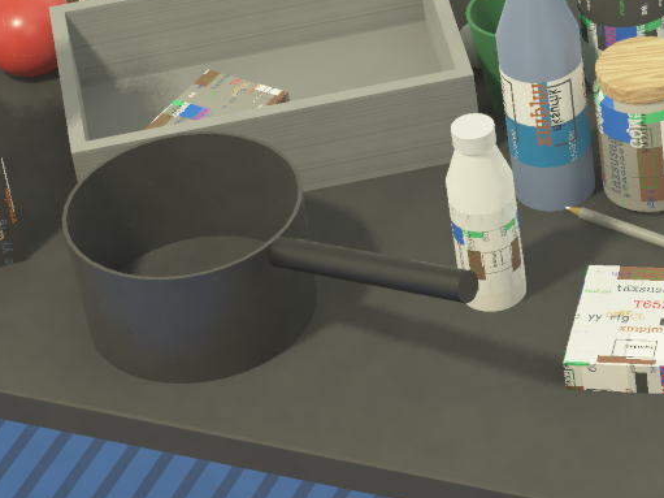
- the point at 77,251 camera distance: 2.33 m
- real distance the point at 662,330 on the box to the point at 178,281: 0.33 m
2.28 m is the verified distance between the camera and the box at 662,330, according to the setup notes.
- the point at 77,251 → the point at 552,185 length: 0.36 m
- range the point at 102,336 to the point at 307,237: 0.16 m
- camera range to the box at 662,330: 2.28 m
